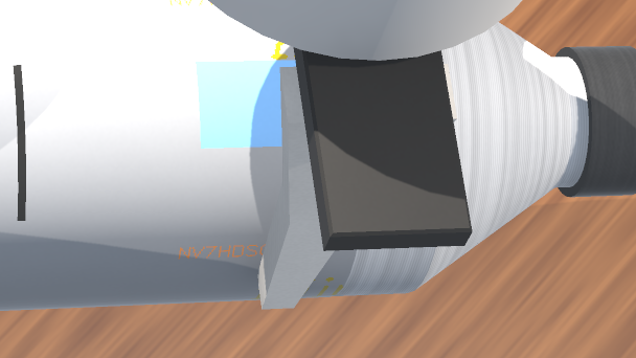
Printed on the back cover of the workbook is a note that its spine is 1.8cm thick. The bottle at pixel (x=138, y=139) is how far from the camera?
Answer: about 50.3cm
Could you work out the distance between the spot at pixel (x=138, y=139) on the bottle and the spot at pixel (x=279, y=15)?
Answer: about 7.5cm
